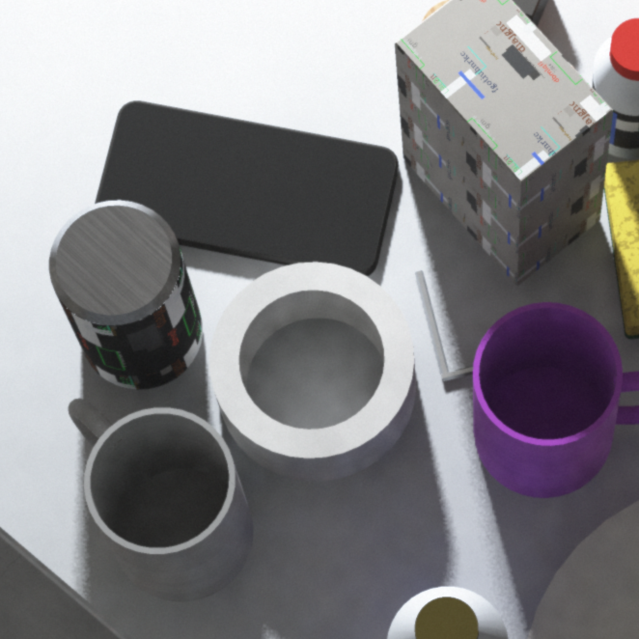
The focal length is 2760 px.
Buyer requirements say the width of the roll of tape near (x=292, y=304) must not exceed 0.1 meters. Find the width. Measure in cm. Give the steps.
Distance from the camera ≈ 143.7 cm
Edges: (215, 394), (412, 349)
Size in pixels = √((412 − 215)² + (394 − 349)²) = 202 px
Physical size = distance from the camera × size in pixels / focal length = 143.7 × 202 / 2760 = 10.5 cm
